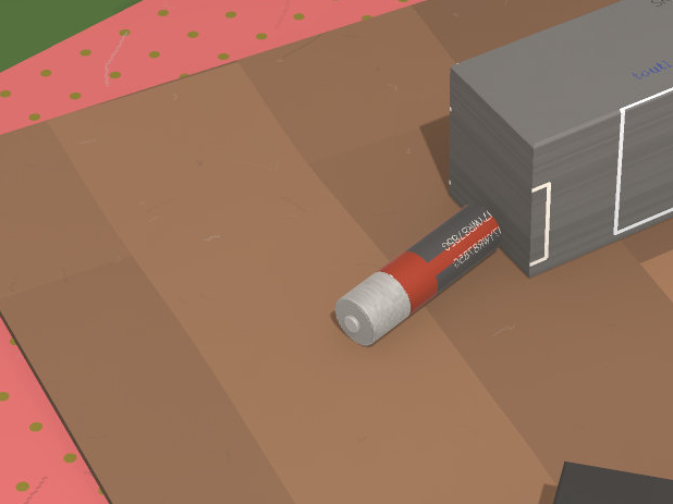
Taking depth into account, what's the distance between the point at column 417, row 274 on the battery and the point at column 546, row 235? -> 37 mm
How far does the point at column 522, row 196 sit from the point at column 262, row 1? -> 147 mm
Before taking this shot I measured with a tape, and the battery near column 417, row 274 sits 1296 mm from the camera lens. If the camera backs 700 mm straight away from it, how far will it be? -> 1996 mm
